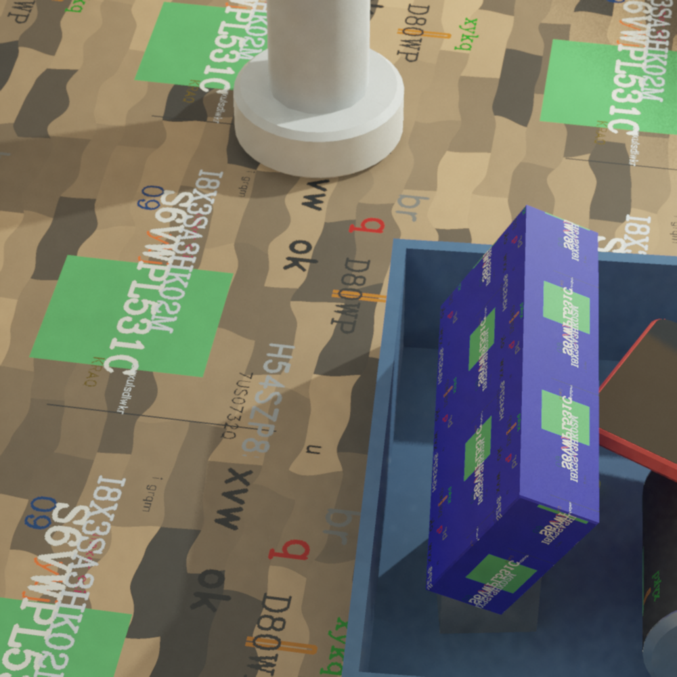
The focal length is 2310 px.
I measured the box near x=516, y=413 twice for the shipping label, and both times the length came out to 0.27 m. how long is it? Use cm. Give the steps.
Real size ~ 27.0 cm (given)
No estimate is needed, so the answer is 27.0 cm.
